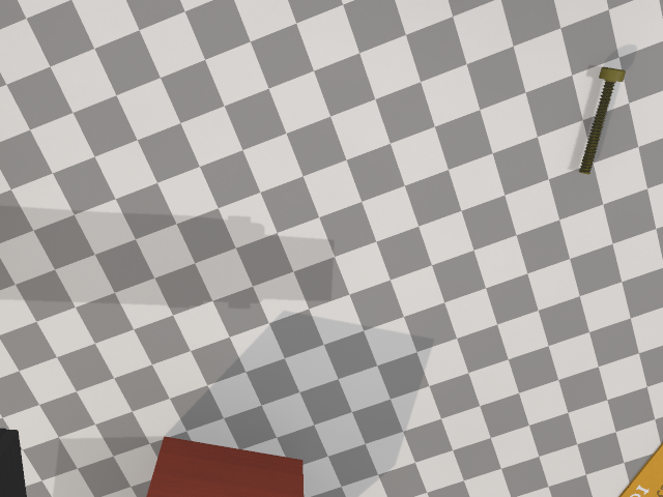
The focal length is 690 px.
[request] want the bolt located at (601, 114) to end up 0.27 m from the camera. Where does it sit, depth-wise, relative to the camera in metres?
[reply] Approx. 0.175 m
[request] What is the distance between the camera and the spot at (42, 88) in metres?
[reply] Approx. 0.168 m
